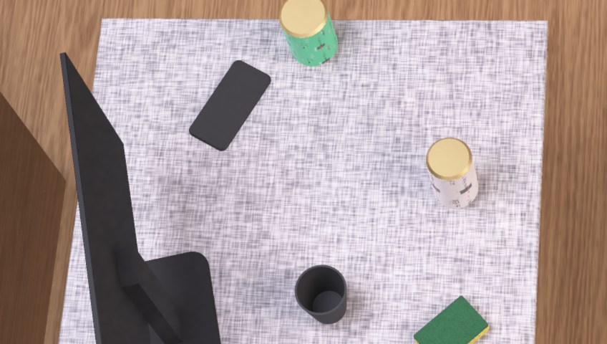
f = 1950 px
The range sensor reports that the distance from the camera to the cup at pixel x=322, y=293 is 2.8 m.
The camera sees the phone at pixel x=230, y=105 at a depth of 2.93 m.
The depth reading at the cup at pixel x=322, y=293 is 2.8 m.
